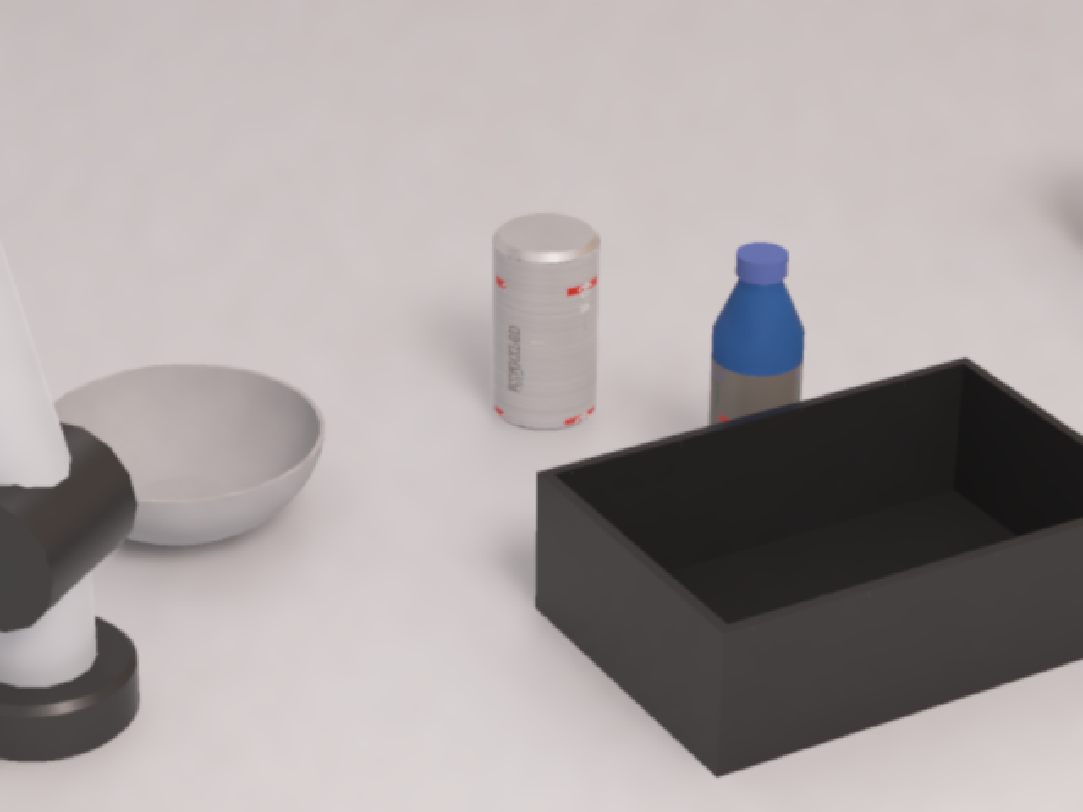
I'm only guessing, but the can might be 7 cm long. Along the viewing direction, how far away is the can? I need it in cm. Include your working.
True size ≈ 13.4 cm
Edge pixels: (544, 430), (547, 214)
Apparent size = √((547 − 544)² + (430 − 214)²) = 216 px
Focal length ≈ 3270 px
Depth = focal length × true size ÷ apparent size = 3270 × 13.4 ÷ 216 = 202.9 cm
